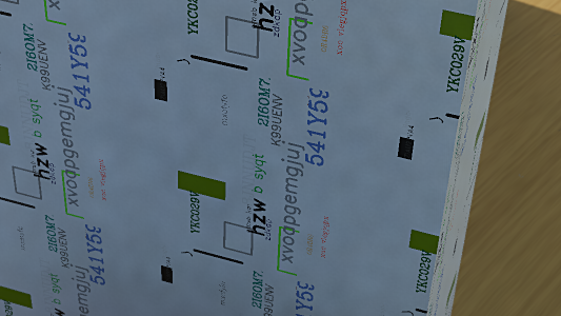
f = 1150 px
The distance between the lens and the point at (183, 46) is 253 mm.
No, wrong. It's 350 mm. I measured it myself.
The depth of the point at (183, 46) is 350 mm.
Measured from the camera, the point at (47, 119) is 387 mm away.
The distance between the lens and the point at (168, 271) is 410 mm.
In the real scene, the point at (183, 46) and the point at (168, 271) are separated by 96 mm, point to point.
